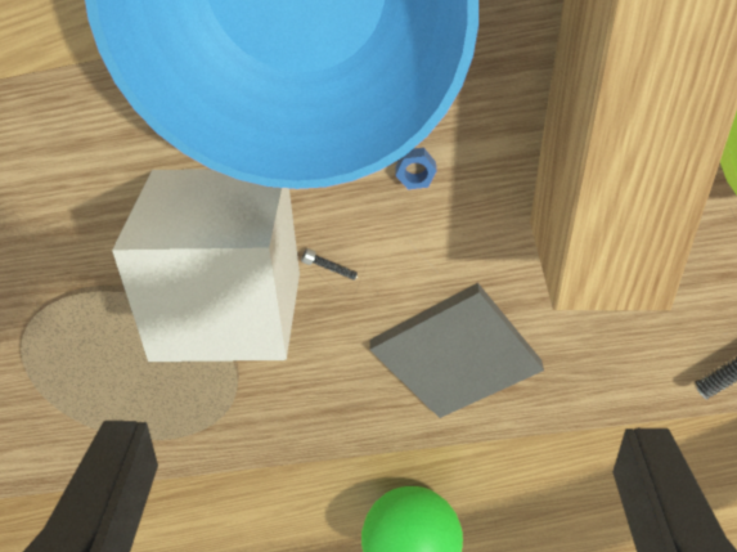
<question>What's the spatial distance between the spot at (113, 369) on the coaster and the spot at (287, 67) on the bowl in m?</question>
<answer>approximately 0.168 metres</answer>
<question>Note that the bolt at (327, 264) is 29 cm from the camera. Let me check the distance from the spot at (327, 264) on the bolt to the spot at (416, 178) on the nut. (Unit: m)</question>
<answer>approximately 0.052 metres</answer>
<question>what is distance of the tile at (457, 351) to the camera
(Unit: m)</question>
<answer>approximately 0.315 metres</answer>
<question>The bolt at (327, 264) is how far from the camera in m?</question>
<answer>0.29 metres</answer>
